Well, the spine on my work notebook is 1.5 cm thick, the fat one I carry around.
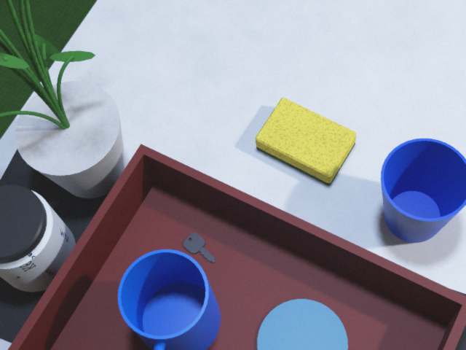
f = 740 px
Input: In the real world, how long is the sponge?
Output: 10.2 cm
